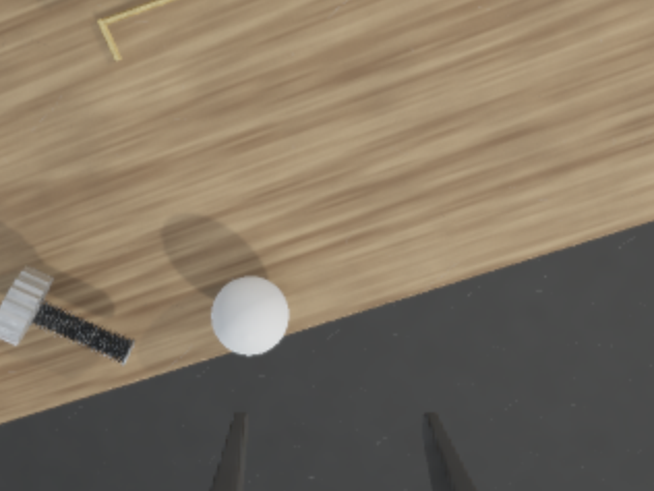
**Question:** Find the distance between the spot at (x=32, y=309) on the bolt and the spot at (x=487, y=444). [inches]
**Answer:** 51.1 in.

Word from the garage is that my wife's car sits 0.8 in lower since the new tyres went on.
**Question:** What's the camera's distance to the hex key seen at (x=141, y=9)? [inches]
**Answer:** 13 in.

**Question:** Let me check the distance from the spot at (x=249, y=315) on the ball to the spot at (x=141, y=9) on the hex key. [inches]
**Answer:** 6.1 in.

